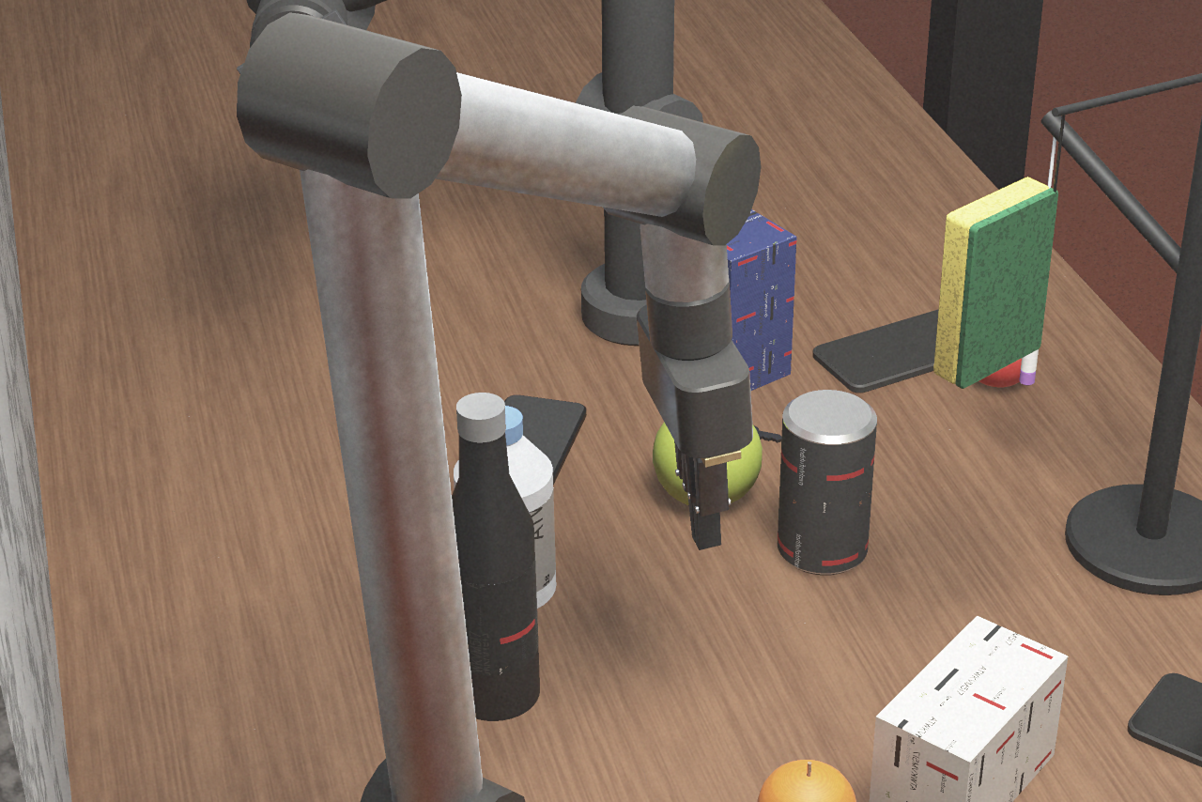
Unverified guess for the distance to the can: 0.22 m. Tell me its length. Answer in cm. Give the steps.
Distance ≈ 151.1 cm
Opposite edges: (822, 574), (831, 390)
Size in pixels = sqrt((831 - 822)^2 + (574 - 390)^2) = 184 px
Focal length ≈ 2120 px
Actual size = distance * size in pixels / focal length = 151.1 * 184 / 2120 = 13.1 cm
